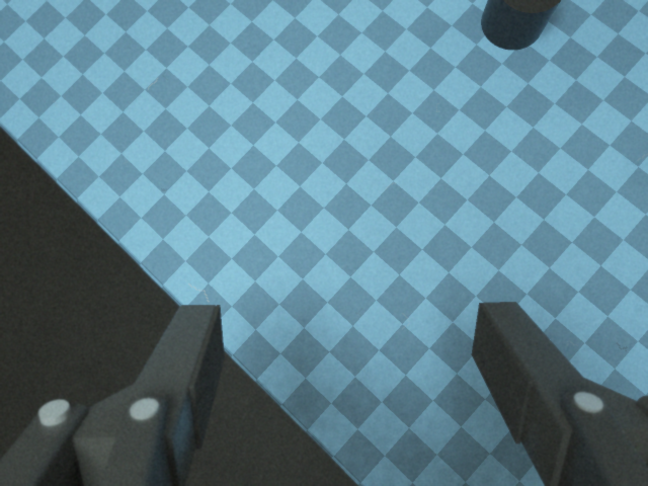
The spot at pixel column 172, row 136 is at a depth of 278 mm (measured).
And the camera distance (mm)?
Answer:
278 mm
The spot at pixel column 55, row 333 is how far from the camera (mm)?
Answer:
Roughly 1057 mm
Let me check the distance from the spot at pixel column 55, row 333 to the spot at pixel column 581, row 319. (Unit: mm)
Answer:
Roughly 1079 mm
